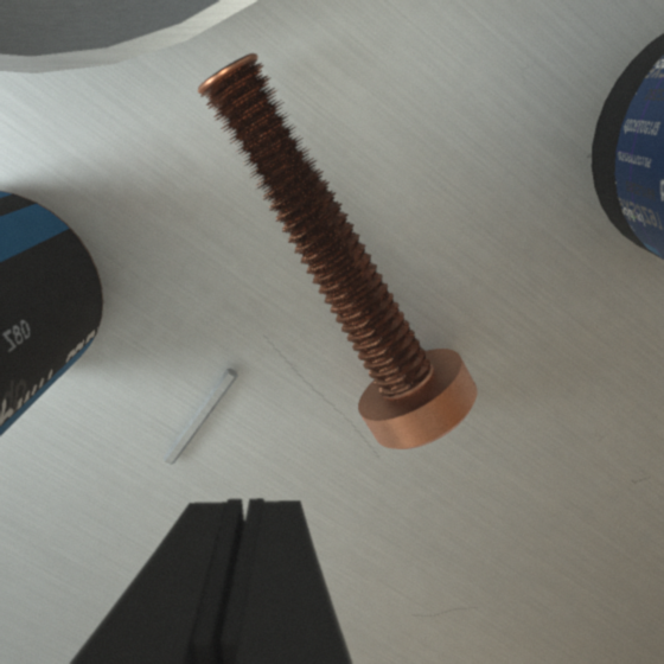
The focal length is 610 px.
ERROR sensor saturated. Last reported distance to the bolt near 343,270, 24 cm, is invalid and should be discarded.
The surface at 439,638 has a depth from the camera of 21.3 cm.
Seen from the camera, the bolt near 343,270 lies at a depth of 14.3 cm.
